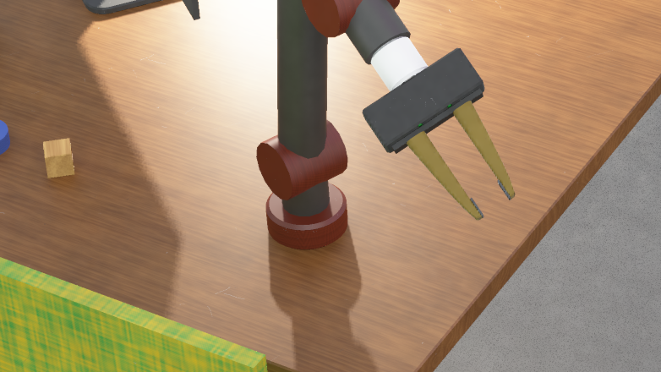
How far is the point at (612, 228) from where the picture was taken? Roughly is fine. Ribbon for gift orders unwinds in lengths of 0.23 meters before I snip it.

Approx. 3.9 meters

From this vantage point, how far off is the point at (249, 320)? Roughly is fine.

Approx. 2.6 meters

